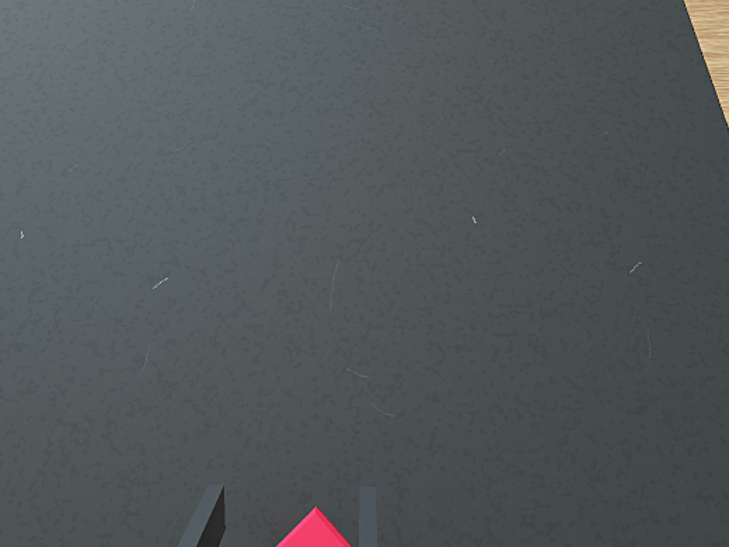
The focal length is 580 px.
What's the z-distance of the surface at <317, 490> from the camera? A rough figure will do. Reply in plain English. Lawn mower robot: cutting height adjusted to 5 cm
The distance from the camera to the surface at <317, 490> is 21 cm.
